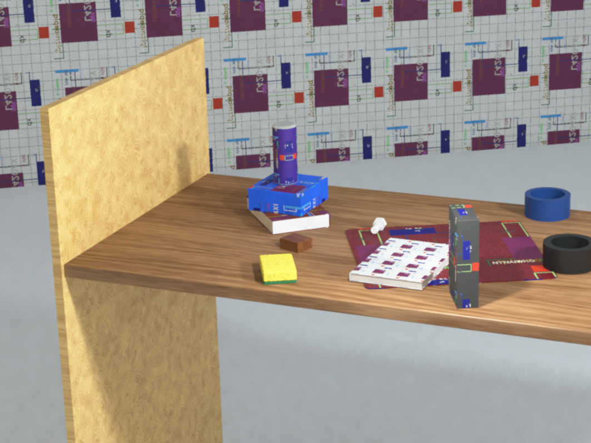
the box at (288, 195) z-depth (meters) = 3.4
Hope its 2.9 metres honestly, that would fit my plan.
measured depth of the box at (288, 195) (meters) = 3.4
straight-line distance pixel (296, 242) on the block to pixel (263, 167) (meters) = 3.6
